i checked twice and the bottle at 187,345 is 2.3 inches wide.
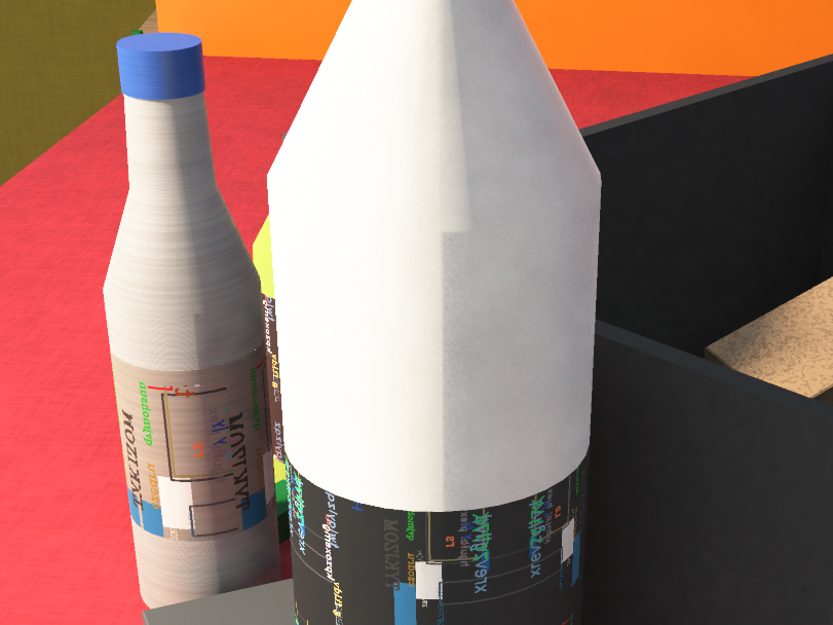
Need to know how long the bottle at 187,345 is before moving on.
8.7 inches
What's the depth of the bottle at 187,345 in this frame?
21.7 inches
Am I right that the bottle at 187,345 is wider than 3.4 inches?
no
